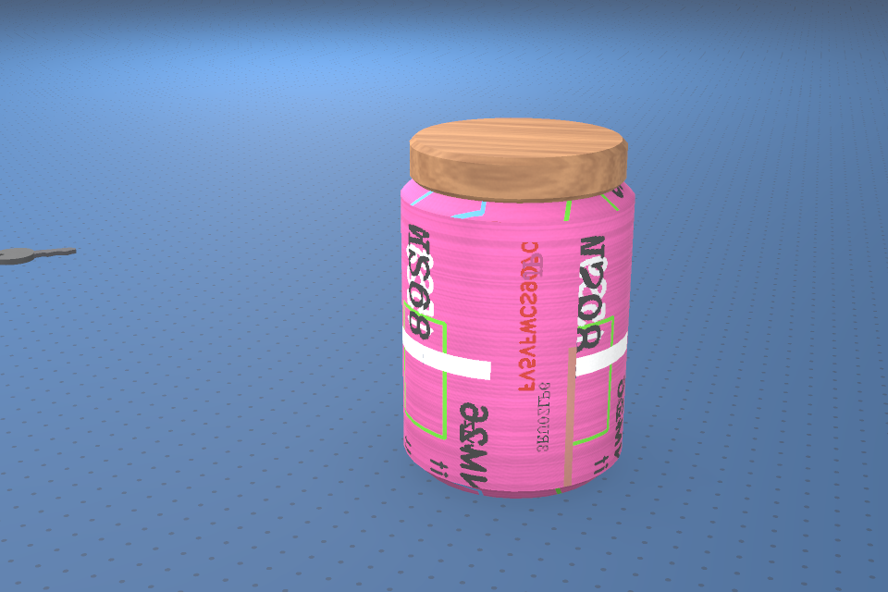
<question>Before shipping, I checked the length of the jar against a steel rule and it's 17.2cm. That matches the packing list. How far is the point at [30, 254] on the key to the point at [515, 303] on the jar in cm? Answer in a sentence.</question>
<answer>The straight-line distance between the point at [30, 254] on the key and the point at [515, 303] on the jar is 50.2cm.</answer>
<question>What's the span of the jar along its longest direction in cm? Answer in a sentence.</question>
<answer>The longest visible dimension of the jar is 17.2cm.</answer>
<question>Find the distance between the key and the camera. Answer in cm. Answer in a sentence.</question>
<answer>The camera sees the key at a depth of 85.7cm.</answer>
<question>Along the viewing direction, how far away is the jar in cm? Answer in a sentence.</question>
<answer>The range from the camera to the jar is 48.1cm.</answer>
